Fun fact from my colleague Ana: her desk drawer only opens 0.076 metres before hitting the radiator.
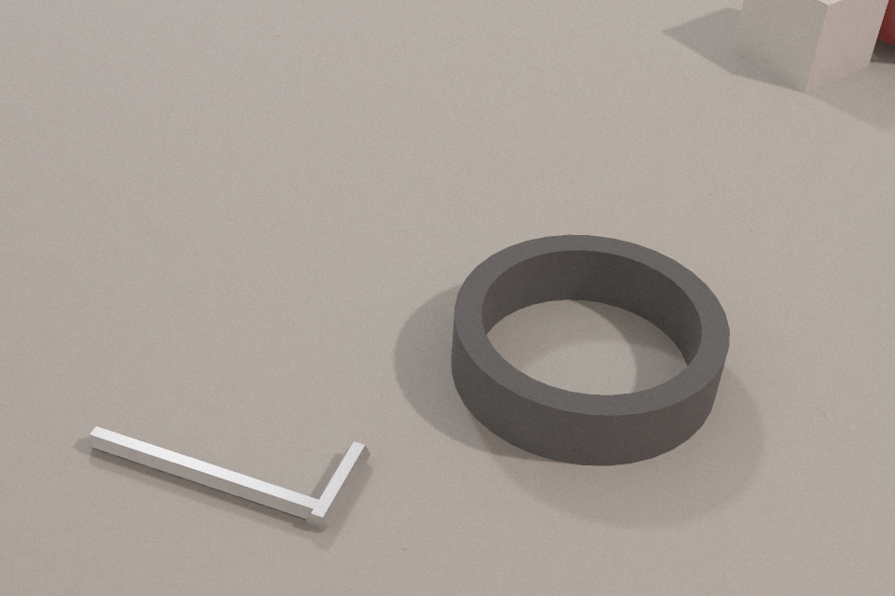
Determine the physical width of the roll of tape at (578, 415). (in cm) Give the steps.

Depth ≈ 43.2 cm
Edges: (454, 316), (719, 383)
Apparent size = sqrt((719 - 454)^2 + (383 - 316)^2) = 273 px
Focal length ≈ 1270 px
Real size = depth * apparent size / focal length = 43.2 * 273 / 1270 = 9.3 cm
